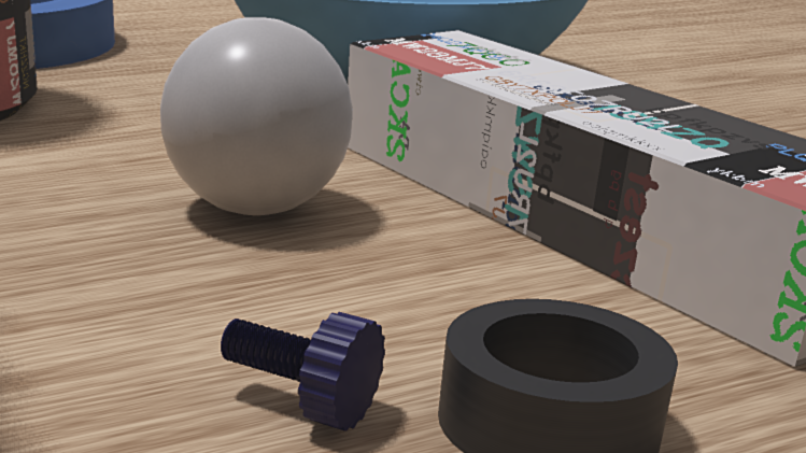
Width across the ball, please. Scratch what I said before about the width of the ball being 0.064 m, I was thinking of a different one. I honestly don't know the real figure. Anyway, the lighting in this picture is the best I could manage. Probably around 0.056 m.
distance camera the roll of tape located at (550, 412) Around 0.221 m.
